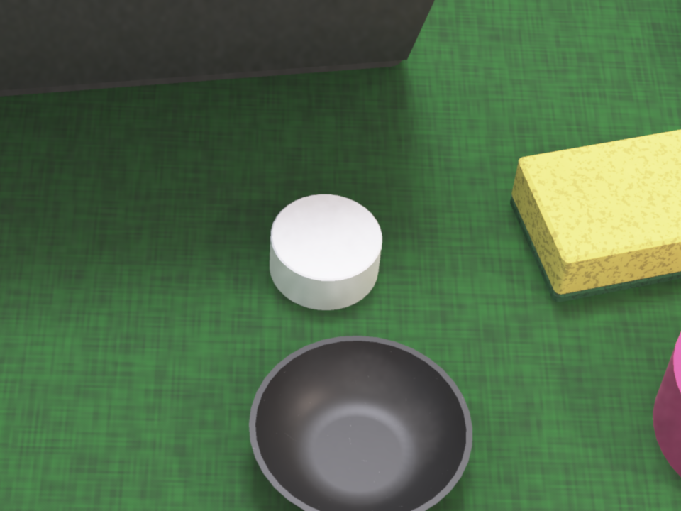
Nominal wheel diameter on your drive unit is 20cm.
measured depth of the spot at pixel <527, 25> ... 102cm
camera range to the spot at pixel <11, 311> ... 86cm
